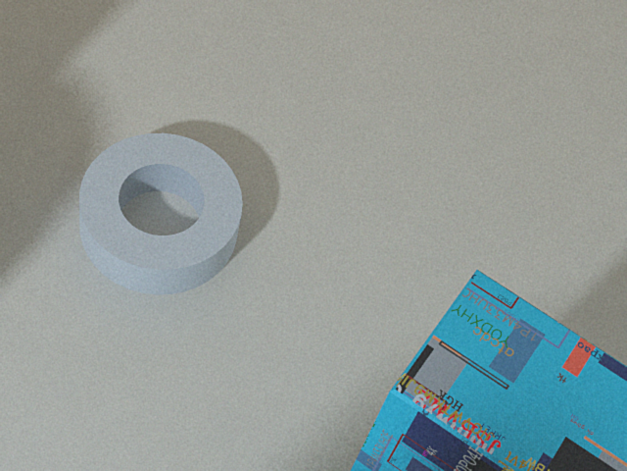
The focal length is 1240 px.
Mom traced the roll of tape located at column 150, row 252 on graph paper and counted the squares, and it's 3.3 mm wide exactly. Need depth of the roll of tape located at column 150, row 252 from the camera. I'd say 452 mm.
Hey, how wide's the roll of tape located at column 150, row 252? Roughly 60 mm. The 3.3 mm figure must have the wrong number or unit.
